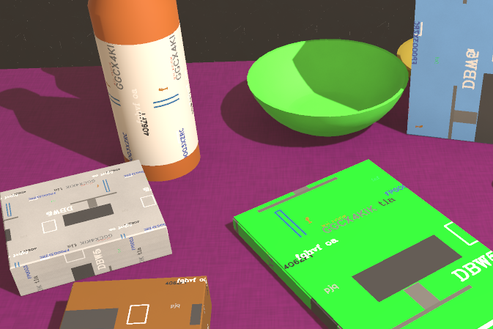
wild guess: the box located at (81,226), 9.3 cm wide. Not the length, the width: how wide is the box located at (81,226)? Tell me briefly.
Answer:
roughly 10 cm
